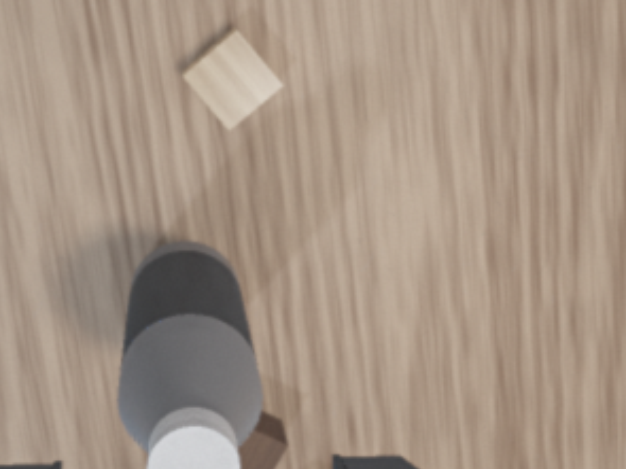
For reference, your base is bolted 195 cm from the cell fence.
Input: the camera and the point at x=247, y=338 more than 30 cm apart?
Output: Yes
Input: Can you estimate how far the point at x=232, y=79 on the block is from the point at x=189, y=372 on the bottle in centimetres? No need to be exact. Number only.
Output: 15
